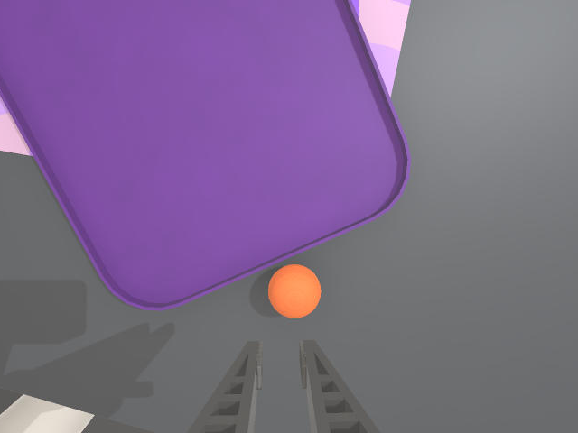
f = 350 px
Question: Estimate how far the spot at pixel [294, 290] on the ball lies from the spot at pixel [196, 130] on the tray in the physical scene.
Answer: 5.5 inches

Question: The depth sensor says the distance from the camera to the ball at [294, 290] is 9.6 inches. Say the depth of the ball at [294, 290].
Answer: 9.6 inches

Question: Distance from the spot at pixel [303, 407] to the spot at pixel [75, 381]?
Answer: 7.7 inches

